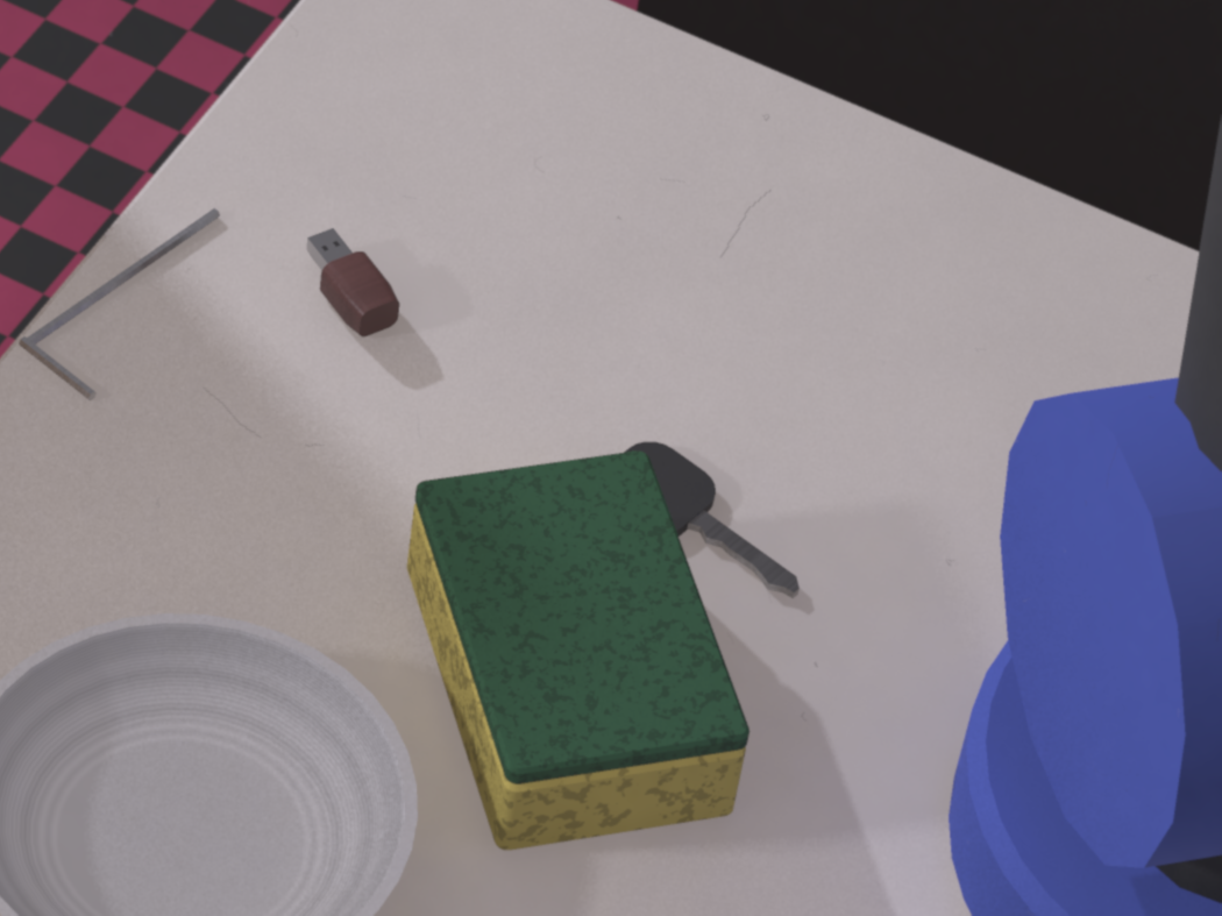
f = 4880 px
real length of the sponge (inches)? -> 3.9
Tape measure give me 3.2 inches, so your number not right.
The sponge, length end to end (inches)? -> 3.2
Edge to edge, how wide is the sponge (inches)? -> 2.2
